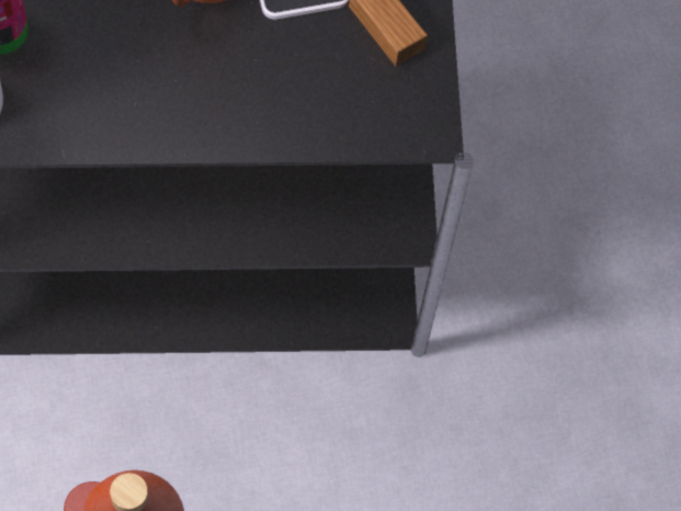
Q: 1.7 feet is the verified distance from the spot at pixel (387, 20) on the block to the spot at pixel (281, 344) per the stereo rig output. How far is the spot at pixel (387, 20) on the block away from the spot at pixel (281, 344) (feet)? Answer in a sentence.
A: I get 1.7 feet.
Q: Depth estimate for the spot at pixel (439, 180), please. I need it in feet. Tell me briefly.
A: Depth: 7.4 feet.
